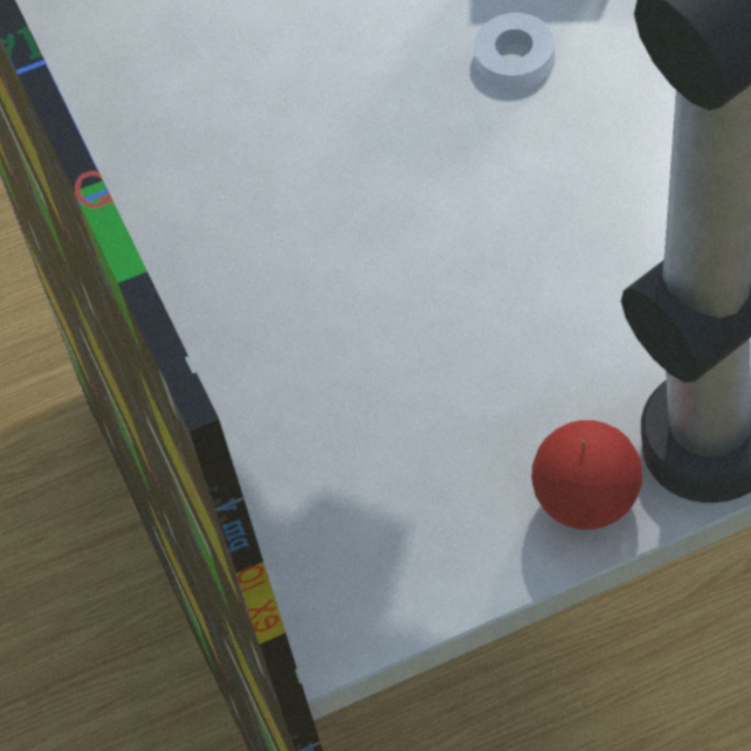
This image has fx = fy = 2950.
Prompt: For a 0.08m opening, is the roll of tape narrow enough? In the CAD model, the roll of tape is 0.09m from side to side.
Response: no

